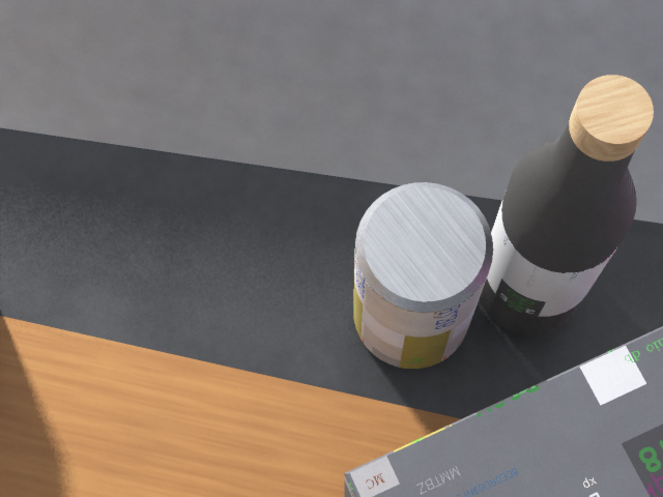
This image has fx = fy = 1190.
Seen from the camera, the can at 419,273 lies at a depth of 0.558 metres.
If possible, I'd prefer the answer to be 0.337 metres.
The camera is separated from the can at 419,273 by 0.558 metres.
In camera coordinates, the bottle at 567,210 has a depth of 0.52 metres.
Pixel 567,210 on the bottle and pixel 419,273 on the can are 0.078 metres apart.
